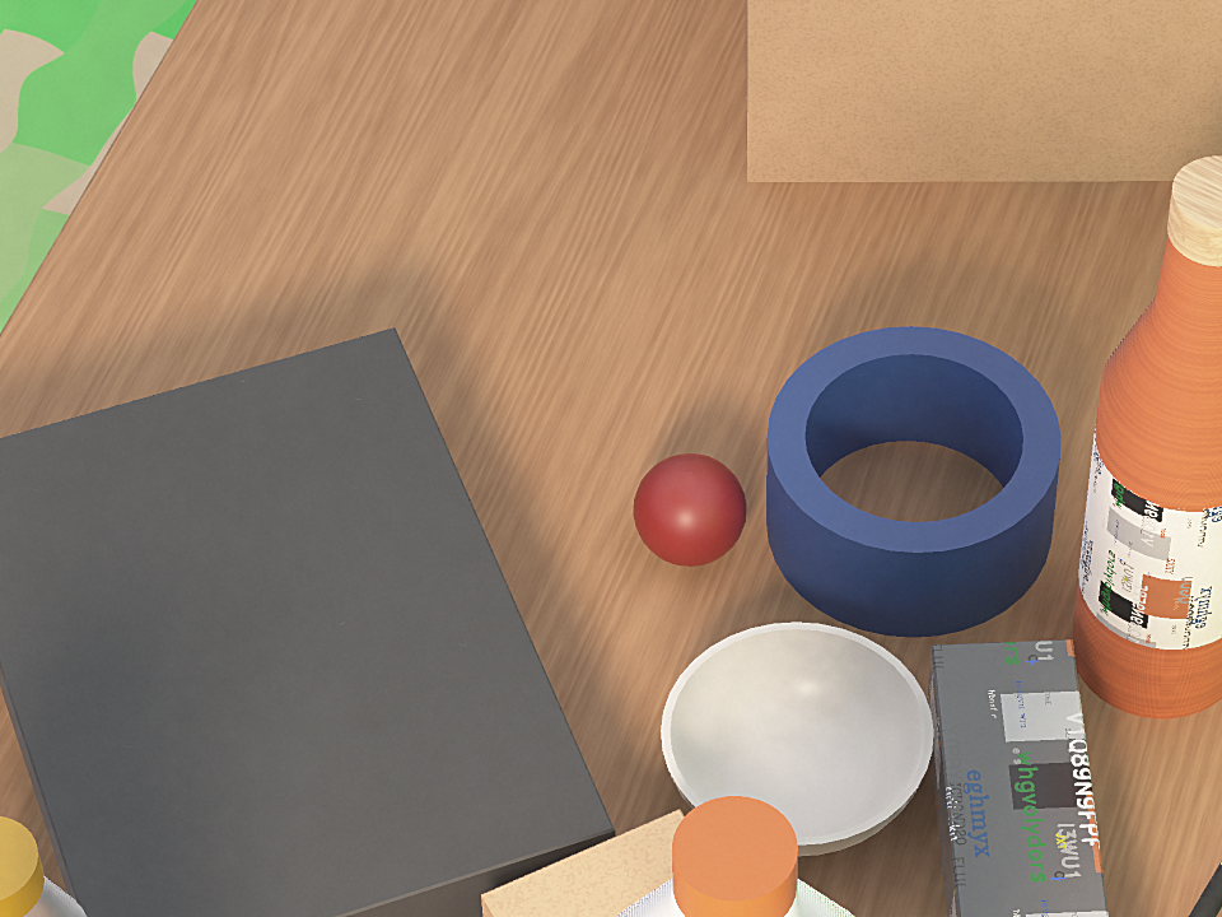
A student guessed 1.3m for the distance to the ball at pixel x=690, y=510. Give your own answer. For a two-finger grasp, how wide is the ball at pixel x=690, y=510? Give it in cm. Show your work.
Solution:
Distance from the camera ≈ 134.3 cm
Endpoints: (634, 510), (745, 510)
Span in the image = 745 − 634 = 111 px
Focal length ≈ 3860 px
Actual span = distance from the camera × span in the image / focal length = 134.3 × 111 / 3860 = 3.9 cm
